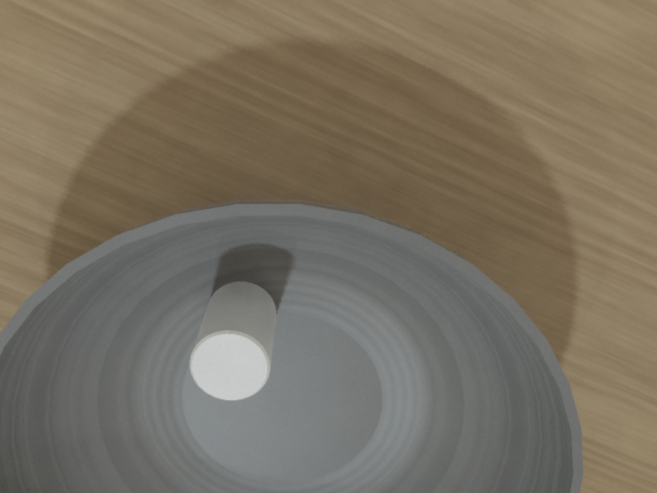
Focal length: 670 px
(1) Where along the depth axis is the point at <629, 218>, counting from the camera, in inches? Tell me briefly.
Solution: About 9in from the camera.
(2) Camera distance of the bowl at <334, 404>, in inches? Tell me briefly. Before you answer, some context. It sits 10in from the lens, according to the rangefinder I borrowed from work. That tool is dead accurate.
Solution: The answer is 10in.
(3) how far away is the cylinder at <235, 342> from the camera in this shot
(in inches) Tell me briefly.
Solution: The camera is 8in from the cylinder at <235, 342>.
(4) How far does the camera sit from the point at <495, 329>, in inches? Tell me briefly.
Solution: 8in.
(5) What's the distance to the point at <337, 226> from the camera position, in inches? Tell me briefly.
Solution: 8in.
